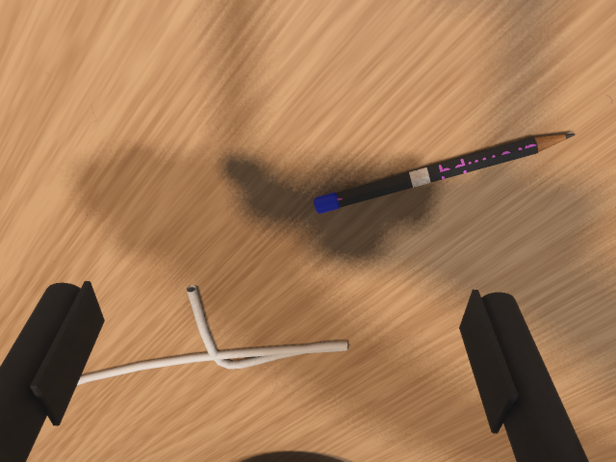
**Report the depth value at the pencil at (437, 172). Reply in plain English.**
I'd say 21.7 cm.

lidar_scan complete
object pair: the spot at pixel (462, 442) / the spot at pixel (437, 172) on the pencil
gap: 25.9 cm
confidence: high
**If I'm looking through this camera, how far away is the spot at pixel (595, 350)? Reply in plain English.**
Depth: 30.3 cm.

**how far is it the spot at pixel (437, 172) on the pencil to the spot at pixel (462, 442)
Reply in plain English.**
It comes to 25.9 cm.

